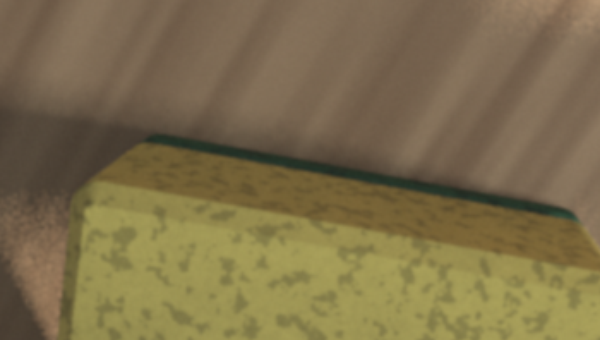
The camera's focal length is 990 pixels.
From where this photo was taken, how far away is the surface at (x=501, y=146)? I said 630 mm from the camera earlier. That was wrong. Roughly 129 mm.
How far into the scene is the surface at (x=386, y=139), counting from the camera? 130 mm or so.
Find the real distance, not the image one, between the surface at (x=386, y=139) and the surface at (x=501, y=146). Approximately 15 mm.
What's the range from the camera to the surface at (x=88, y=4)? Approximately 130 mm.
